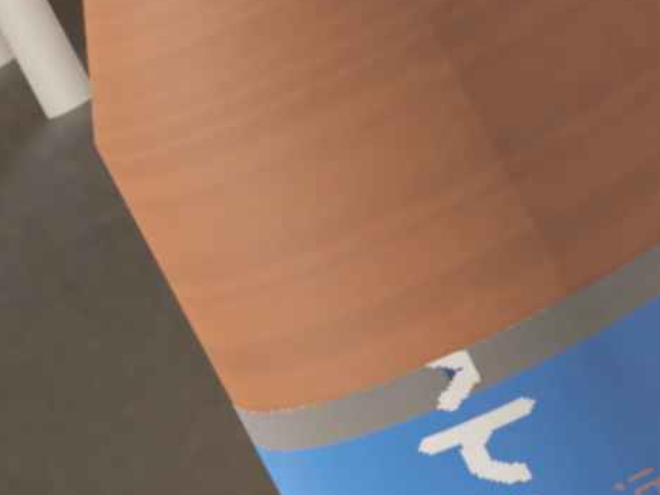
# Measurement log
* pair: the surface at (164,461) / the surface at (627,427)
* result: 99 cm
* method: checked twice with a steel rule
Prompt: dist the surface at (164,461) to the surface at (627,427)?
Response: 99 cm

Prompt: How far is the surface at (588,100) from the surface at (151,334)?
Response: 125.1 cm

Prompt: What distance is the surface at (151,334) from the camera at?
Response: 184.3 cm

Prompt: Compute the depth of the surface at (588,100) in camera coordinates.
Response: 59.9 cm

